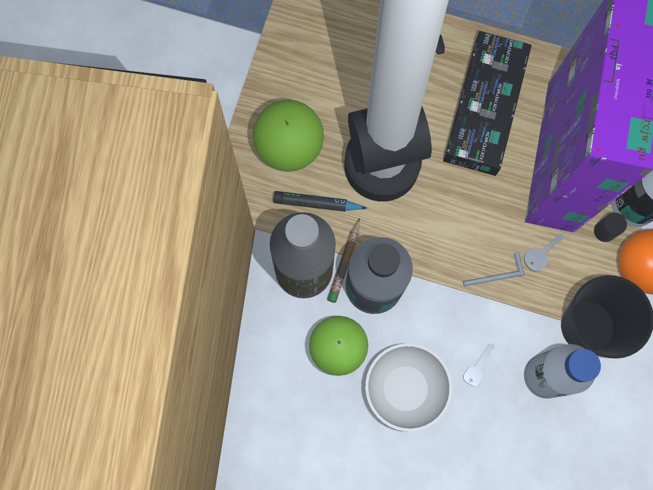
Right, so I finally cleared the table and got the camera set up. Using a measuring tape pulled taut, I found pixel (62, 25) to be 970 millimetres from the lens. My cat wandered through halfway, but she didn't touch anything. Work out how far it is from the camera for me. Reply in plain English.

Depth: 970 millimetres.

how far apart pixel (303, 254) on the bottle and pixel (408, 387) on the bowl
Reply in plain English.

I get 211 millimetres.

